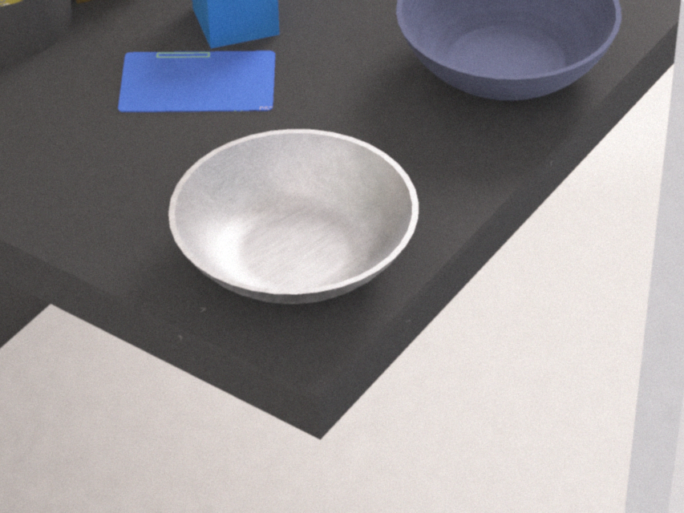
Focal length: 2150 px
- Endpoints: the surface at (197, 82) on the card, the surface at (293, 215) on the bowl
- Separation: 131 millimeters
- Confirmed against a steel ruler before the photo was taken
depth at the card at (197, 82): 1213 millimeters
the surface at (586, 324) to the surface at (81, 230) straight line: 1305 millimeters
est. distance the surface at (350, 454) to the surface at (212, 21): 1059 millimeters
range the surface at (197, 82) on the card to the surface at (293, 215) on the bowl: 131 millimeters
